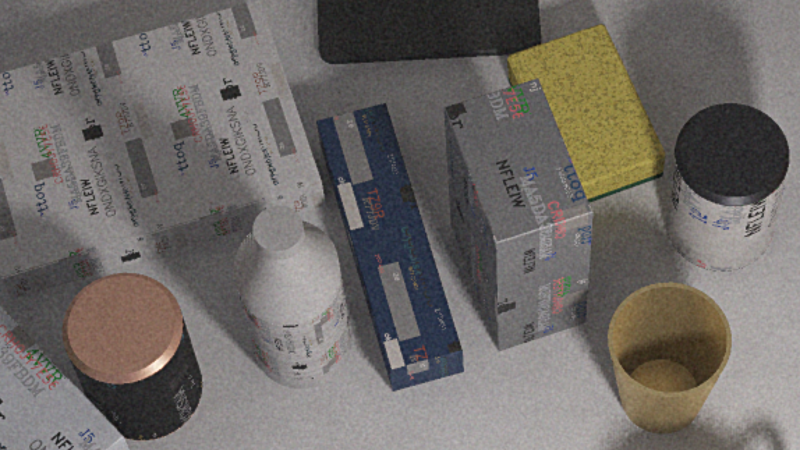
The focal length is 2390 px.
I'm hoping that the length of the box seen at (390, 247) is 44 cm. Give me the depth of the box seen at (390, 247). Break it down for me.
Physical span ≈ 19.5 cm
Endpoints: (351, 112), (430, 380)
Span in pixels = √((430 − 351)² + (380 − 112)²) = 279 px
Depth = focal length × physical span ÷ span in pixels = 2390 × 19.5 ÷ 279 = 167.0 cm
